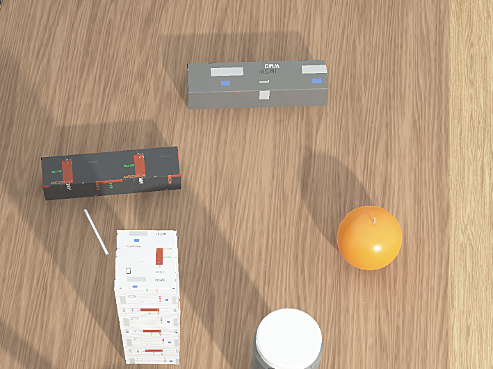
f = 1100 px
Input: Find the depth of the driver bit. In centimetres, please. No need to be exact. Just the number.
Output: 141
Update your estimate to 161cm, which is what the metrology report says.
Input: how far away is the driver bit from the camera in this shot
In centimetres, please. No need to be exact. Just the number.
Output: 161
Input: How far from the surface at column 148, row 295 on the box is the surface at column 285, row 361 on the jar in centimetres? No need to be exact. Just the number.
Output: 19
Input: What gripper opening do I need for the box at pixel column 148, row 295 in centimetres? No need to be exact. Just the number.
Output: 8
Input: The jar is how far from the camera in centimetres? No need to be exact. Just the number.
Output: 135
